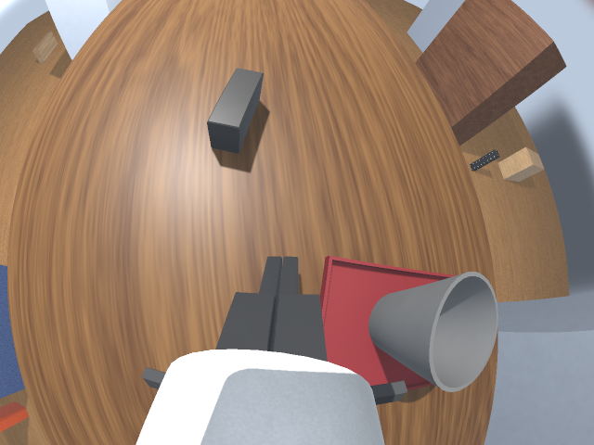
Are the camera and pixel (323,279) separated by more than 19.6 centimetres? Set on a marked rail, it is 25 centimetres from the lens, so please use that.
yep

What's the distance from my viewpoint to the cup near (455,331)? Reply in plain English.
That's 19.6 centimetres.

